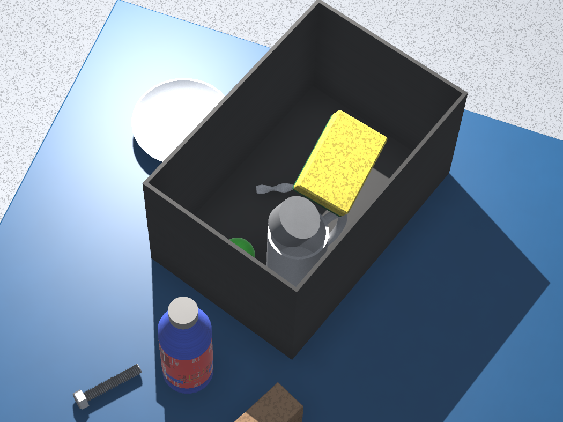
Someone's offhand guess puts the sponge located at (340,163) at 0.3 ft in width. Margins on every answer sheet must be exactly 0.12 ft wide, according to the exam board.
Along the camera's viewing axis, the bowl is 5.9 ft out.
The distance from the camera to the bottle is 5.1 ft.
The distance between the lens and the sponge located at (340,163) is 5.3 ft.
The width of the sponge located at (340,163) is 0.2 ft.
